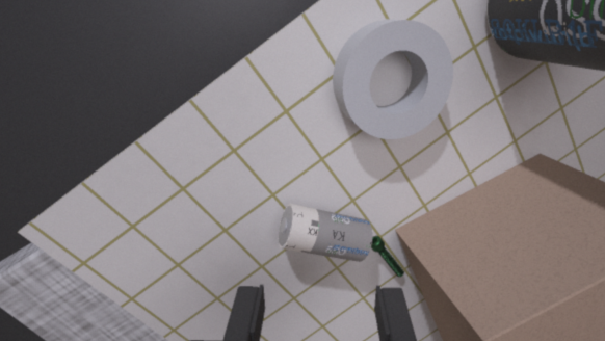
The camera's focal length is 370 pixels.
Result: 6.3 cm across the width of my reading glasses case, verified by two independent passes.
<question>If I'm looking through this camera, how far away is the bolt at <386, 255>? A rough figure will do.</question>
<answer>About 24 cm.</answer>
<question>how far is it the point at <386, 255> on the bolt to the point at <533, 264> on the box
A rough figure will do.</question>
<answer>Around 9 cm, point to point.</answer>
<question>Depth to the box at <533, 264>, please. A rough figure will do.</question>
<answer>It's roughly 18 cm from the lens.</answer>
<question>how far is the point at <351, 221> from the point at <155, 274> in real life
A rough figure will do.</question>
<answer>Somewhere around 12 cm.</answer>
